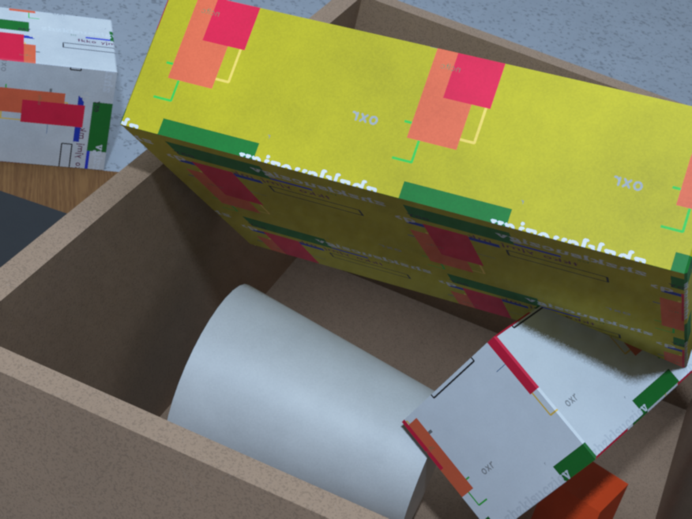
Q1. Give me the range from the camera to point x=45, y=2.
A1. 40.5 inches.

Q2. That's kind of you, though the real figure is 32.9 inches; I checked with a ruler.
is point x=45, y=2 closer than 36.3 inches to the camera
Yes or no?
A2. Yes.

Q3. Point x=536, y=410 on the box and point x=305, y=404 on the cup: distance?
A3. 3.4 inches.

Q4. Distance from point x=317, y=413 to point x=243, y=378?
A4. 1.1 inches.

